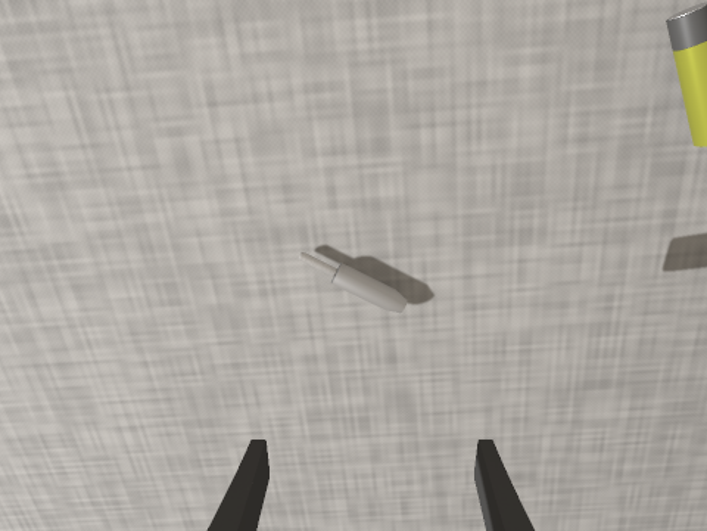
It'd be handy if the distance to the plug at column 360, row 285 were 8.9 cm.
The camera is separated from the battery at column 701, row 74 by 16.3 cm.
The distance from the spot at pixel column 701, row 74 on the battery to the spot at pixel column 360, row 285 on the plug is 15.3 cm.
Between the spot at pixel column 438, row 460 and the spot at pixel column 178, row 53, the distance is 23.2 cm.
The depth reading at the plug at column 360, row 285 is 20.8 cm.
